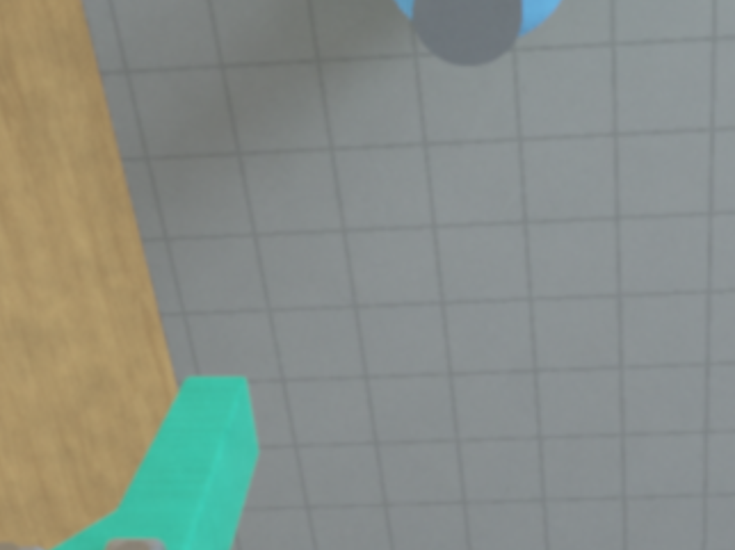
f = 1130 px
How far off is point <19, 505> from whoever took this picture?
The depth is 1701 mm.
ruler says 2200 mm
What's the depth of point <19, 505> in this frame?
The depth is 2200 mm.
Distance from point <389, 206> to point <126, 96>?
Straight line: 172 mm.
